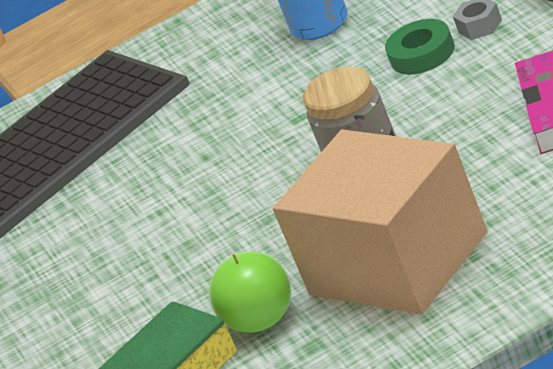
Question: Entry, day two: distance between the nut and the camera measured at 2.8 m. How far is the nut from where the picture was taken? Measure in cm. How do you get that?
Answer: Distance from the camera ≈ 280.0 cm (given)
There's nothing to calculate: the depth is 280.0 cm.
